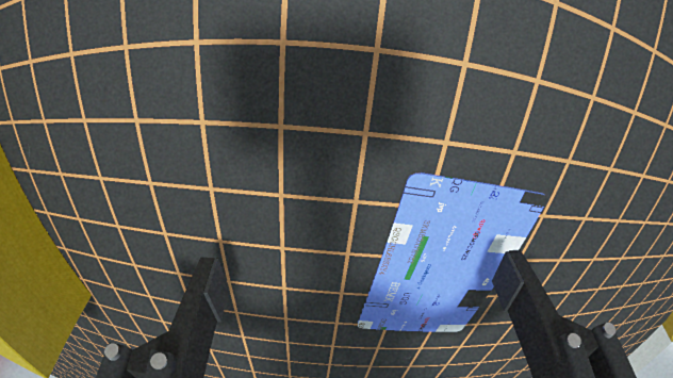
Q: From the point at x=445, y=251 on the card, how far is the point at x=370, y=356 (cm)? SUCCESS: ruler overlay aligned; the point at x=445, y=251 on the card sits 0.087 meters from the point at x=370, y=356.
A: 8.7
